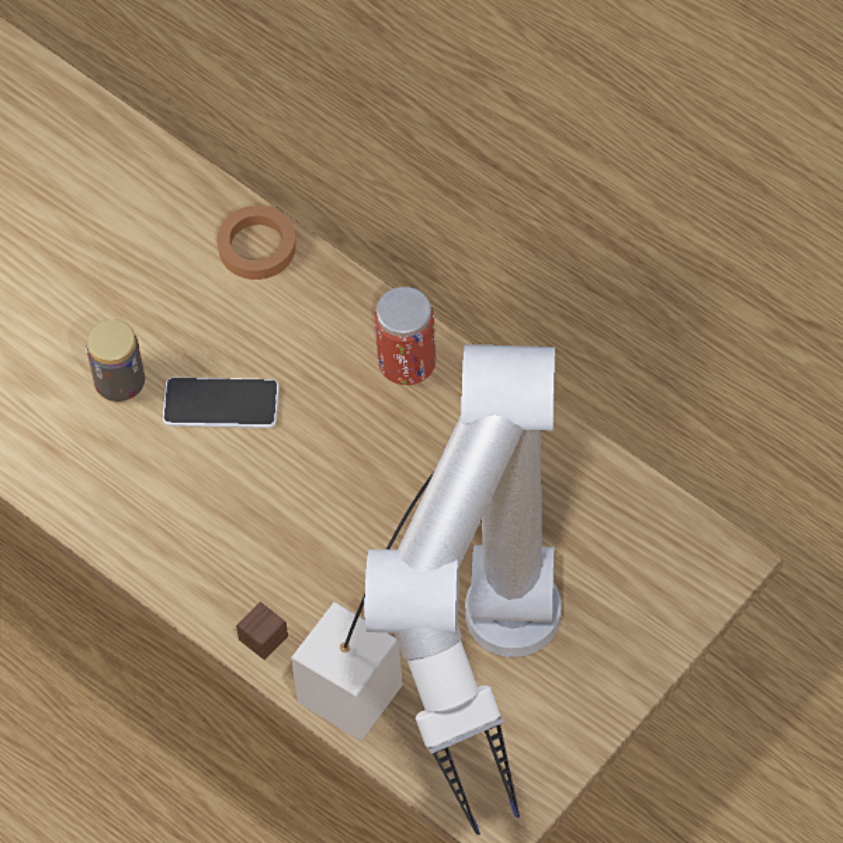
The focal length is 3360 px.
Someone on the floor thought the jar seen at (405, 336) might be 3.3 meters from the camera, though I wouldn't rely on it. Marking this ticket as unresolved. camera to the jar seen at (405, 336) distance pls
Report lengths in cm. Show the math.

True span: about 7.7 cm
Edge pixels: (377, 335), (433, 335)
Span in the image = 433 - 377 = 56 px
Distance = focal length * true span / span in the image = 3360 * 7.7 / 56 = 462.0 cm
